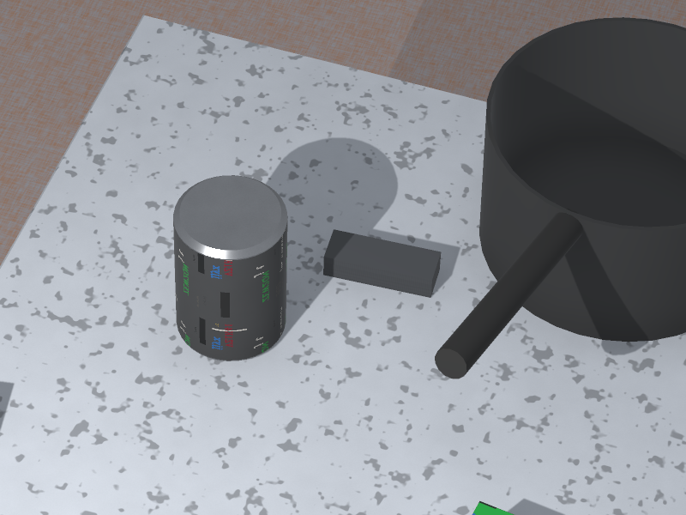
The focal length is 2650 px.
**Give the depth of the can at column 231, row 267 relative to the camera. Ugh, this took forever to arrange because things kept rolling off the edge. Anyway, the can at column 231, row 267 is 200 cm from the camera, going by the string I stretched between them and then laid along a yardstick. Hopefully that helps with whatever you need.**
200 cm

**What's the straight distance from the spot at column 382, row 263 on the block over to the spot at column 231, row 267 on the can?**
About 18 cm

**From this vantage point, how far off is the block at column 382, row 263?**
About 213 cm

